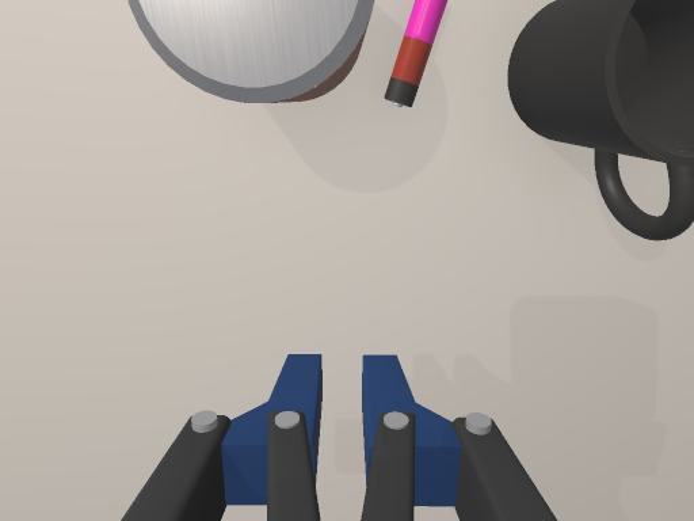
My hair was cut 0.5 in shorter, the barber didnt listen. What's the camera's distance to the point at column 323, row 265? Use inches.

approx. 11 in

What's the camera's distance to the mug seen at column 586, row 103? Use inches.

approx. 6.9 in

